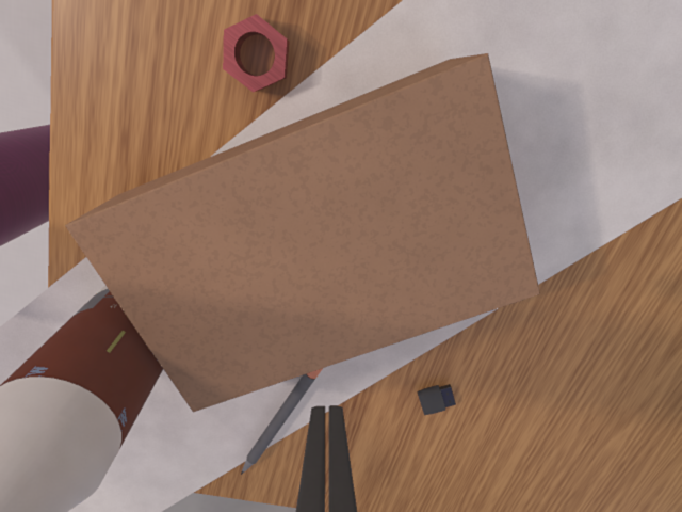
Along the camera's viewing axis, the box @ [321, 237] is 21 centimetres out.
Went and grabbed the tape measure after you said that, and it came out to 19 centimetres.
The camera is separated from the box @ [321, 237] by 19 centimetres.
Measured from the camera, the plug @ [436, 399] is 29 centimetres away.
